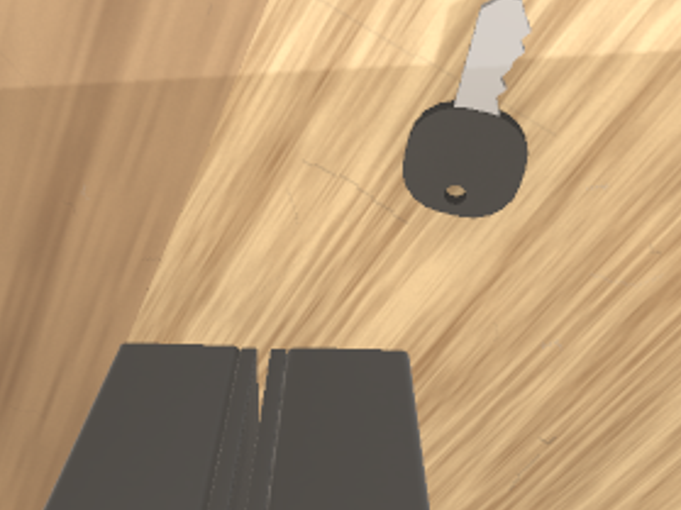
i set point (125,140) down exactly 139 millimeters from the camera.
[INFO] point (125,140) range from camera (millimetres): 139
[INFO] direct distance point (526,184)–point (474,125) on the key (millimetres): 12
